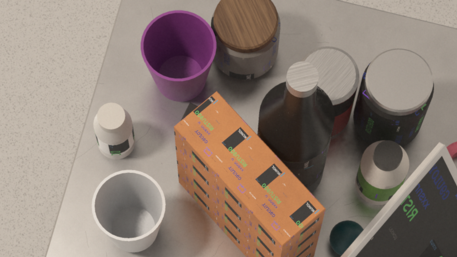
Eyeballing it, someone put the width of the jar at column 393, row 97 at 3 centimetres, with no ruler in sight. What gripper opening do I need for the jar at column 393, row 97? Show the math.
Depth ≈ 167.4 cm
Edges: (359, 89), (428, 107)
Span in the image = √((428 − 359)² + (107 − 89)²) = 71 px
Focal length ≈ 1590 px
Actual span = depth × span in the image / focal length = 167.4 × 71 / 1590 = 7.5 cm
